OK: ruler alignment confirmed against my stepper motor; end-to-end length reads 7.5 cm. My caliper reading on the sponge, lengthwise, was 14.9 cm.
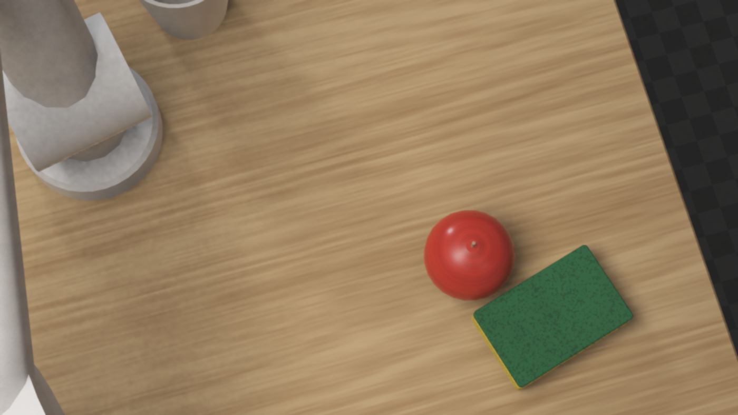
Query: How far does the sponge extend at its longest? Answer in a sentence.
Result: Along its longest axis, the sponge measures 14.9 cm.
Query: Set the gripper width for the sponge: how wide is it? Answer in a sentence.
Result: In reality, the sponge is 9.5 cm wide.
